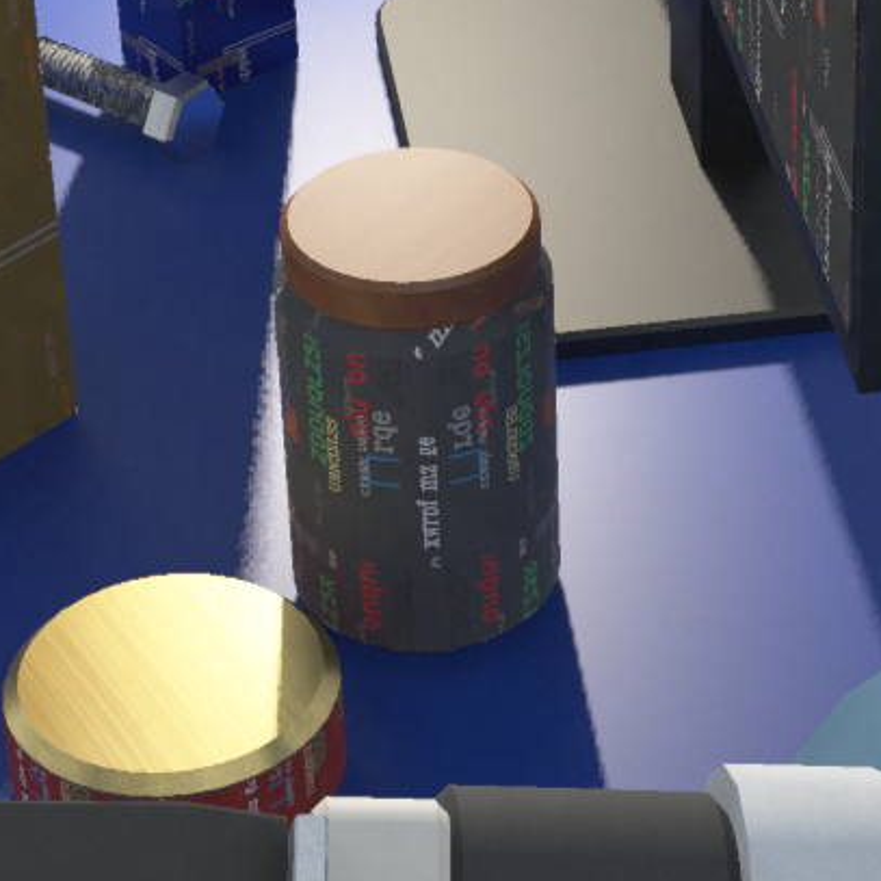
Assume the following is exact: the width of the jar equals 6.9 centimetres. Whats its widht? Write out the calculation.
Real size ≈ 6.9 cm (as stated)
No estimate is needed, so the answer is 6.9 cm.
